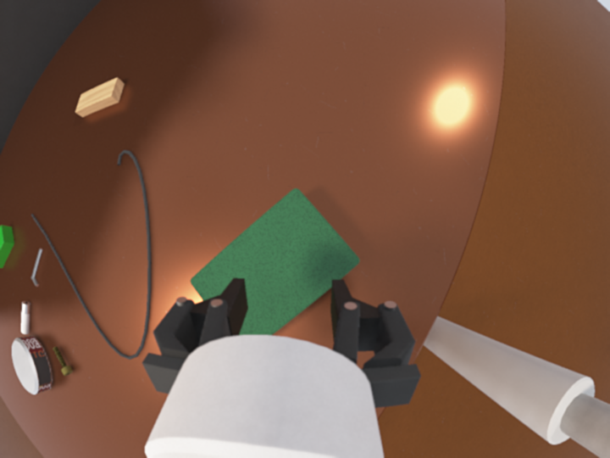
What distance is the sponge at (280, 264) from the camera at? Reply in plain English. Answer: Estimated at 0.19 metres.
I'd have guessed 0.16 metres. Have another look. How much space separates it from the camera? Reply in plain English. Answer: Around 0.19 metres.
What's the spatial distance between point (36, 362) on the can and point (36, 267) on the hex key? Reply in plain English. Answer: I'd say 0.13 metres.
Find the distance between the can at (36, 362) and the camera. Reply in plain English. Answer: Estimated at 0.2 metres.
